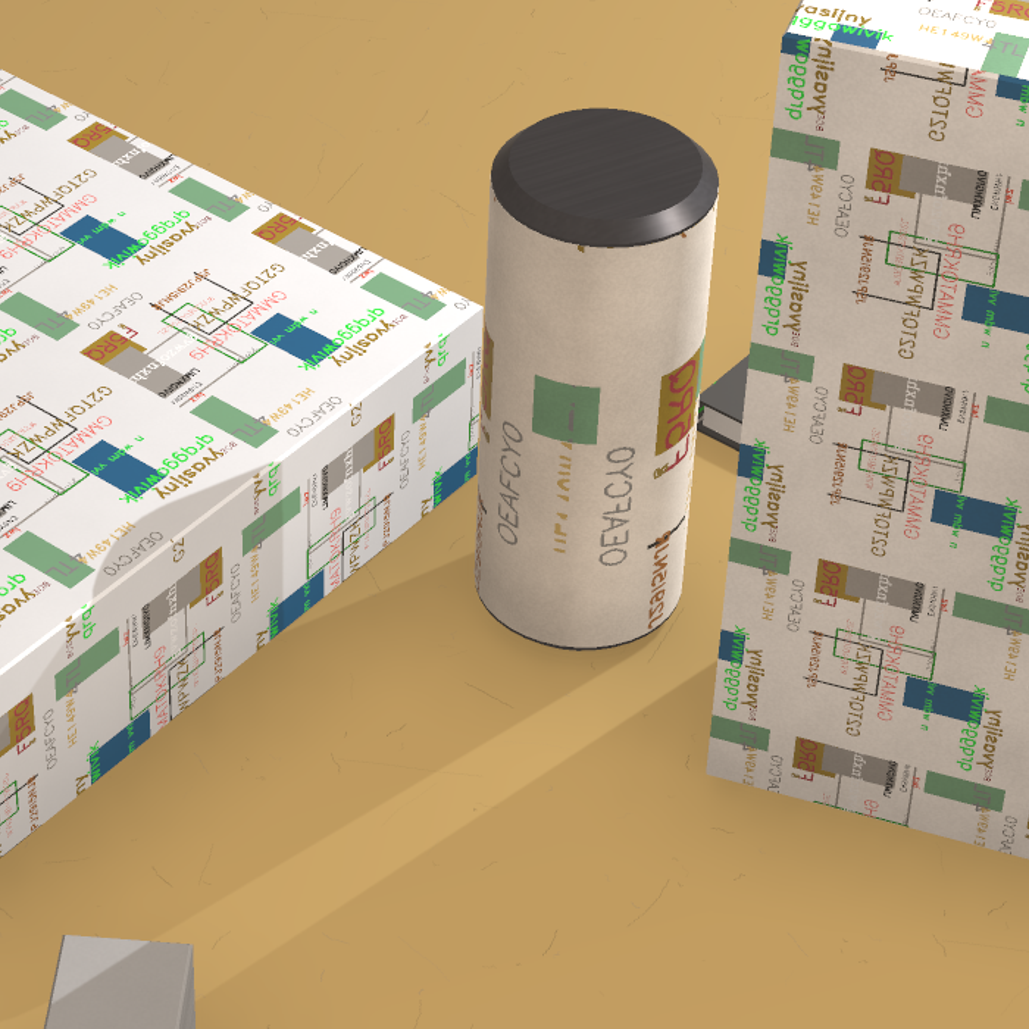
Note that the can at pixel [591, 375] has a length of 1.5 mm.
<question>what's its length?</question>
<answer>It looks closer to 139 mm, so I'd double-check that 1.5 mm.</answer>
